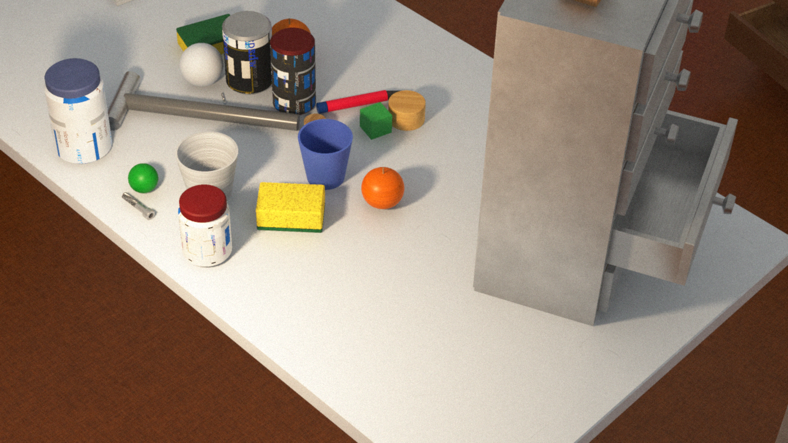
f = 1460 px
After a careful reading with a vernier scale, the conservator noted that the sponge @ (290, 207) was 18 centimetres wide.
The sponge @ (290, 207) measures 18 centimetres across.
